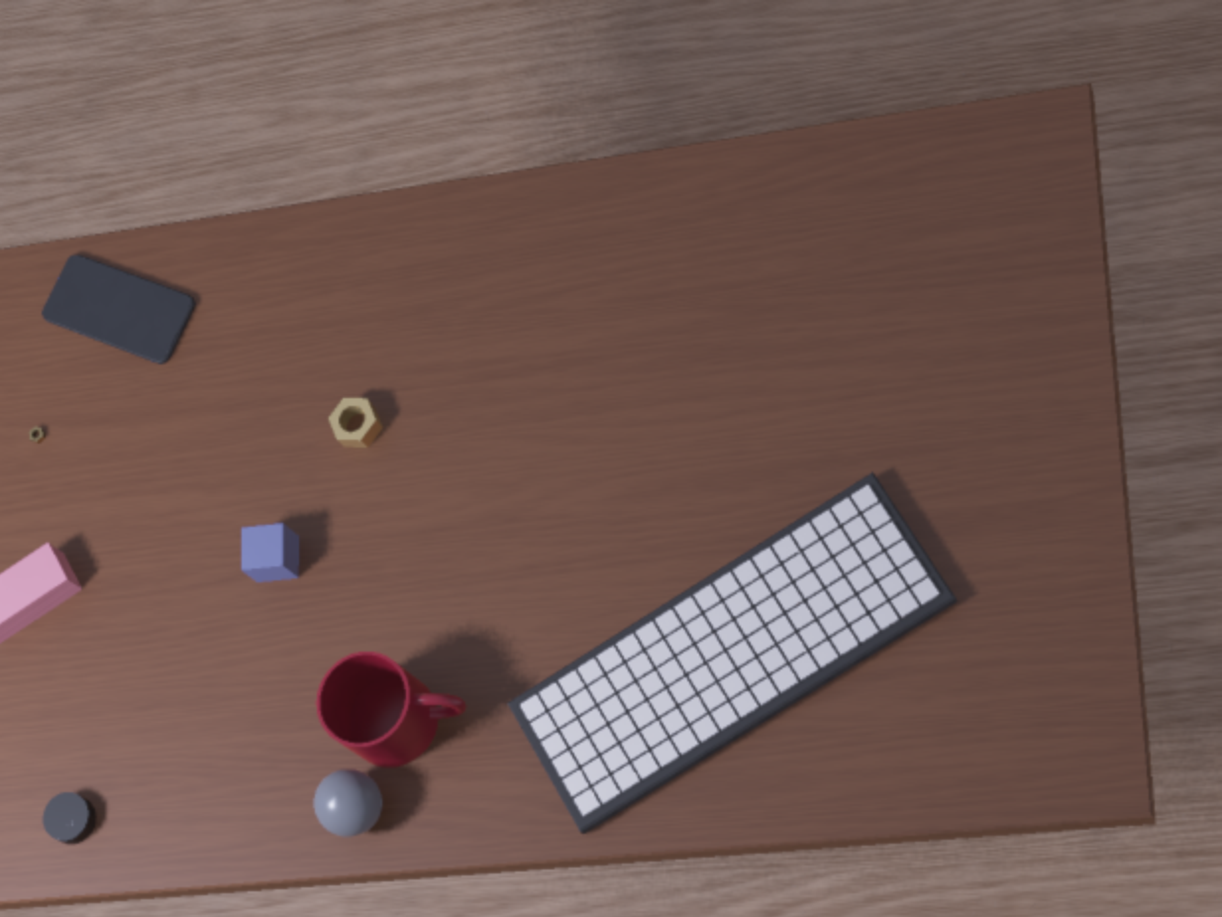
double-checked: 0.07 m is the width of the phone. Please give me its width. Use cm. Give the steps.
Physical size = 7.0 cm (given)
There's nothing to calculate: the width is 7.0 cm.
